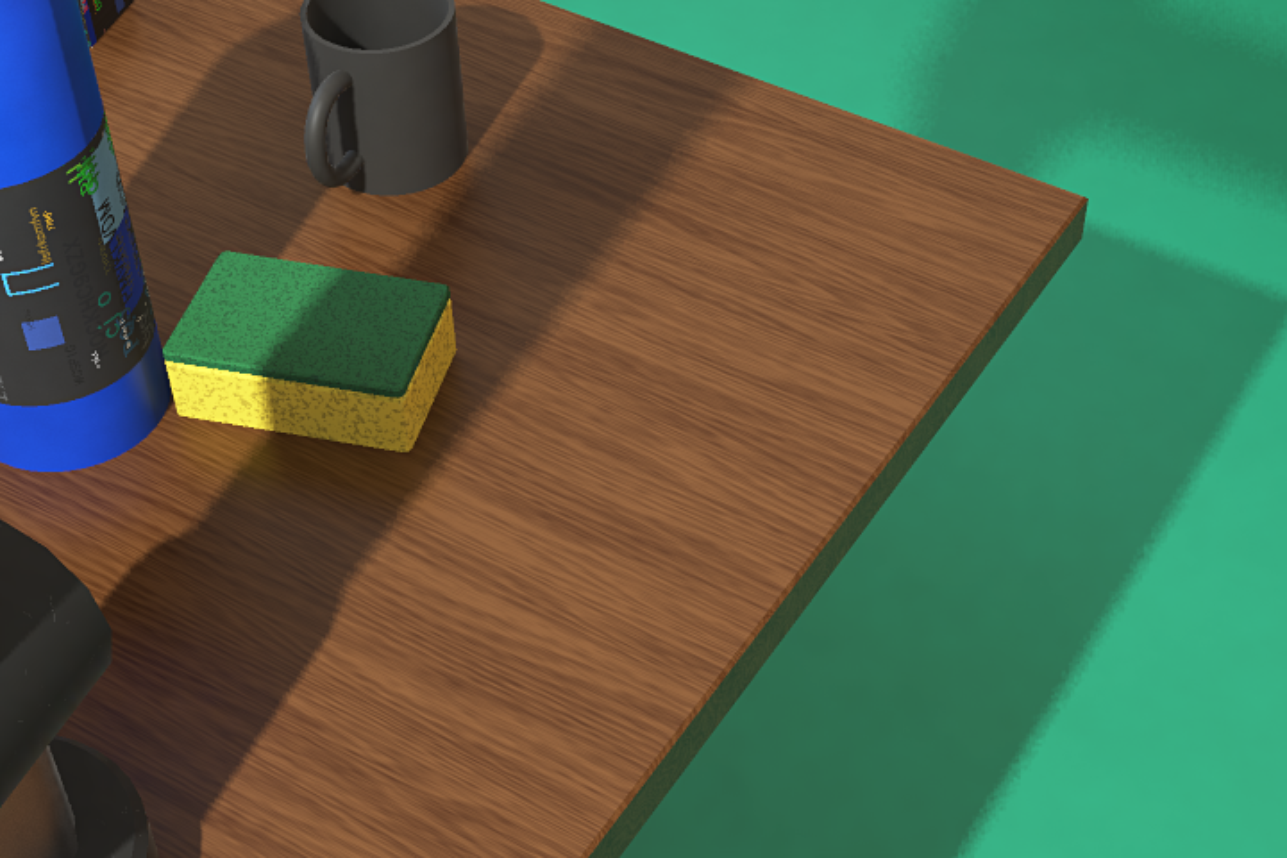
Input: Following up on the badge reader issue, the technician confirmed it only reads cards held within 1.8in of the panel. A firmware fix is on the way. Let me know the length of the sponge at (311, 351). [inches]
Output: 4.7in
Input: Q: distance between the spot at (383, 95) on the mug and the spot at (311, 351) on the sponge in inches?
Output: 6.3in
